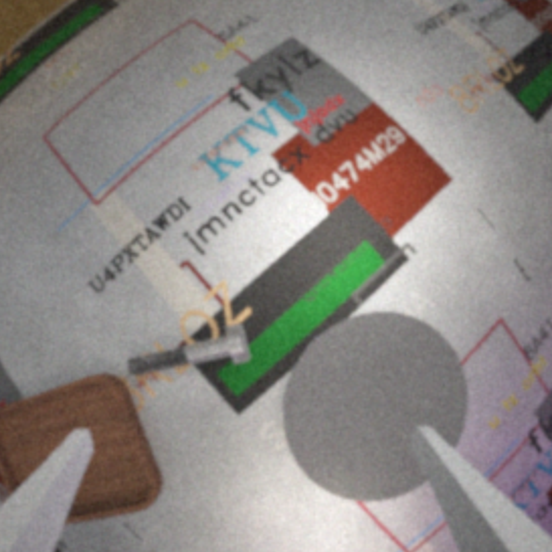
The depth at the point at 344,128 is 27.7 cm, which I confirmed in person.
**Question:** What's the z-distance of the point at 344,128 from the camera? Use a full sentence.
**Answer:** The depth of the point at 344,128 is 27.7 cm.

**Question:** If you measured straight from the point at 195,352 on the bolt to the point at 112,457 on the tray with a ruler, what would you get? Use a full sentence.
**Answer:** The vector from the point at 195,352 on the bolt to the point at 112,457 on the tray has a length of 10.6 cm.

